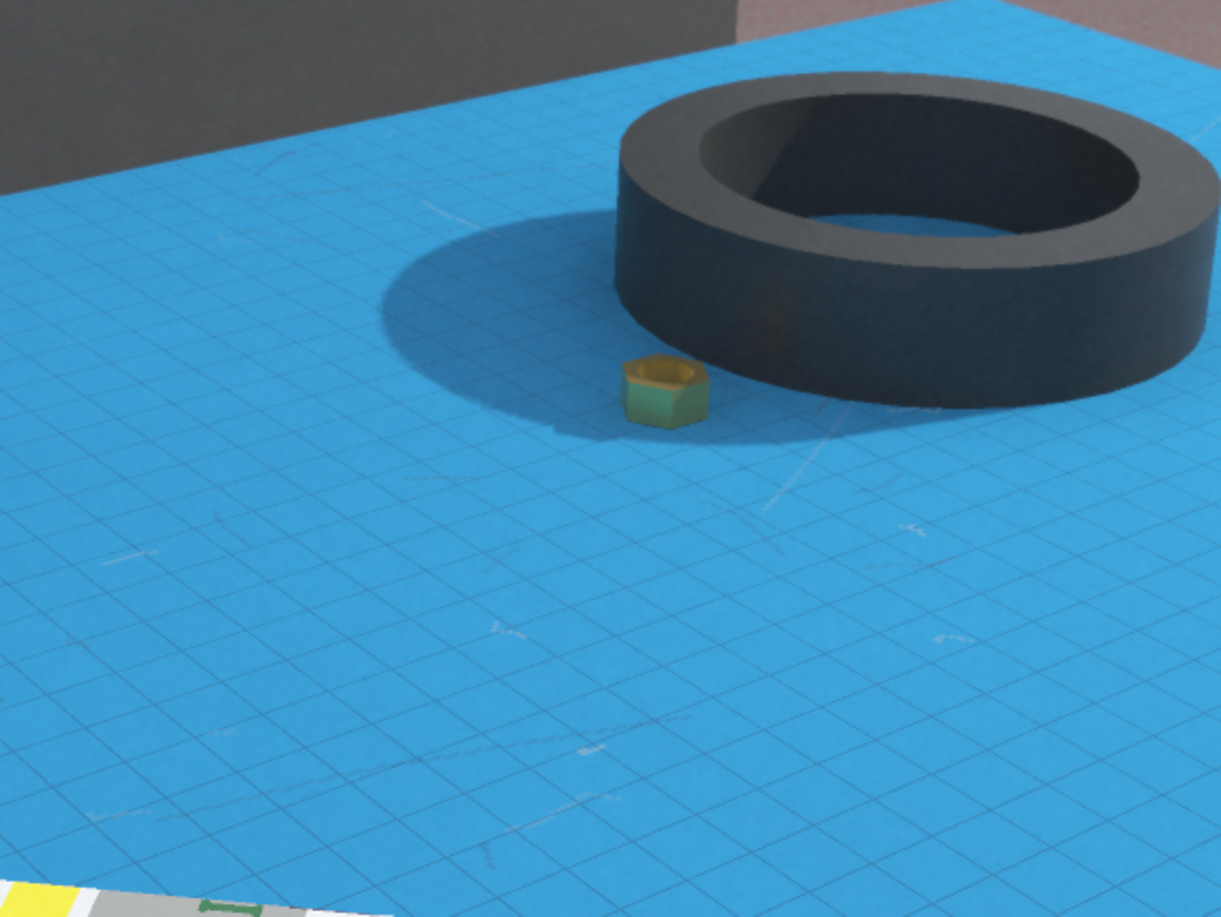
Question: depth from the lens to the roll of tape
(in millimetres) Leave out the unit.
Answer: 429

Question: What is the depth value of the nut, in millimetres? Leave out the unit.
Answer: 424

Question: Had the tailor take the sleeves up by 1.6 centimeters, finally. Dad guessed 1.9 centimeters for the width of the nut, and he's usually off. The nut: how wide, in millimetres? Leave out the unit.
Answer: 13

